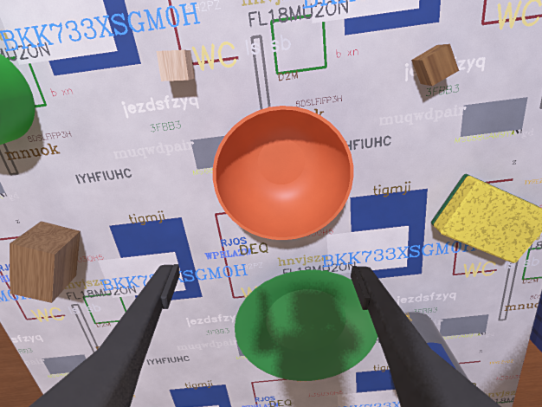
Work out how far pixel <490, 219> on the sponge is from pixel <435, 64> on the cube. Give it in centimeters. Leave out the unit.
17.5
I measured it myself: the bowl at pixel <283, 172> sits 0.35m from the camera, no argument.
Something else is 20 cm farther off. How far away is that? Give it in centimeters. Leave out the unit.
55
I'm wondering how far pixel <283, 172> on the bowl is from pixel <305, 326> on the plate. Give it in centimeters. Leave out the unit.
21.4
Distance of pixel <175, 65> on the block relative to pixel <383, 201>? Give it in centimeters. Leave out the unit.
25.3
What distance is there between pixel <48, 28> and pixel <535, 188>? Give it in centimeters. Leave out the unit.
51.4
